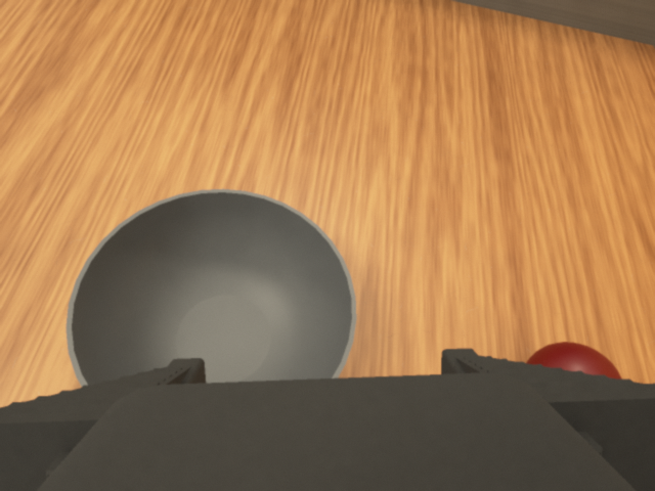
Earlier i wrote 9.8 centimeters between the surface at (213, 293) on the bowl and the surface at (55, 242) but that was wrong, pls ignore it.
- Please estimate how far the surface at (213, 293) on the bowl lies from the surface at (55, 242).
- 13.3 centimeters
